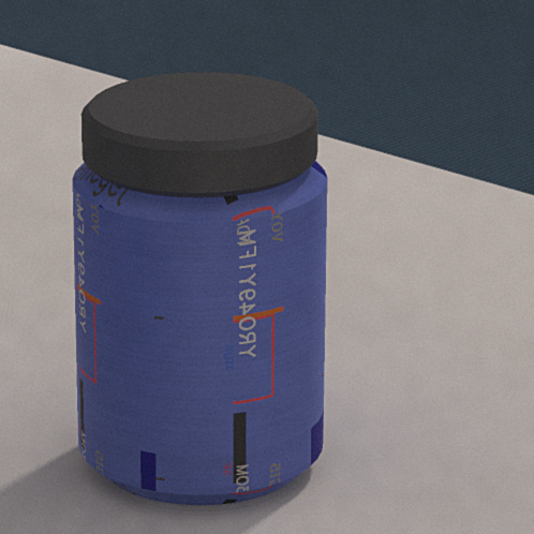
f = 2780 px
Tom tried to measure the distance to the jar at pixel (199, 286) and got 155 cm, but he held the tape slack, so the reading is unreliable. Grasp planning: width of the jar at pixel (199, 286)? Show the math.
Distance from the camera: about 72.9 cm
Edges: (75, 288), (325, 288)
Span in pixels = 325 - 75 = 250 px
Physical span = distance from the camera * span in pixels / focal length = 72.9 * 250 / 2780 = 6.6 cm
